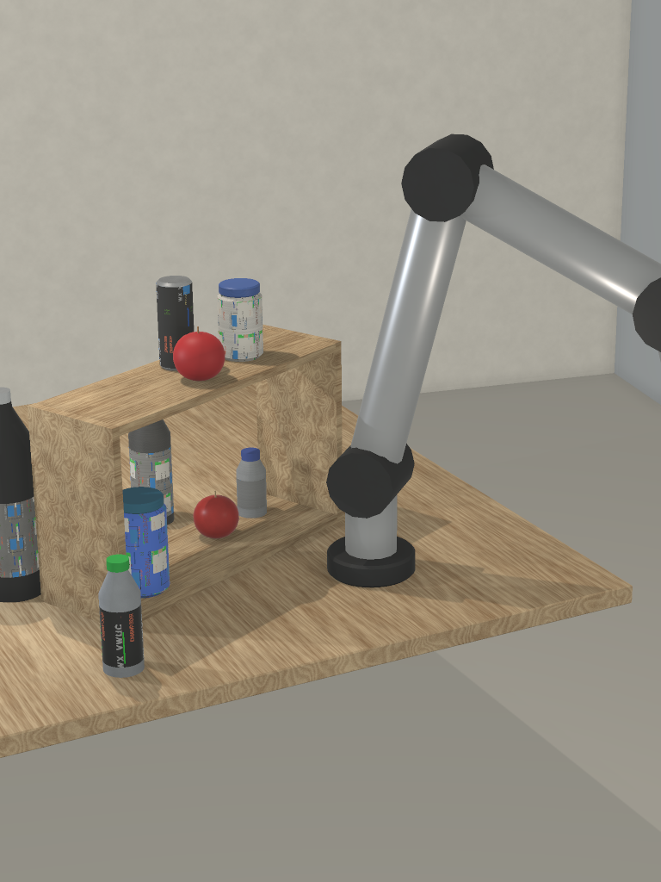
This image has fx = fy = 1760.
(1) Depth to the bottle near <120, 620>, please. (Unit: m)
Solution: About 2.32 m from the camera.
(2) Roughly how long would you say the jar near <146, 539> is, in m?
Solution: Somewhere around 0.16 m.
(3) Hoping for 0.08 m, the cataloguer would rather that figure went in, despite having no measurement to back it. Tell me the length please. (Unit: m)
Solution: Roughly 0.16 m at its longest.
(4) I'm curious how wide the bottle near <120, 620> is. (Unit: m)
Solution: 0.05 m or so.
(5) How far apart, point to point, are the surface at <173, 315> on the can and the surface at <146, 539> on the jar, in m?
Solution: About 0.33 m apart.
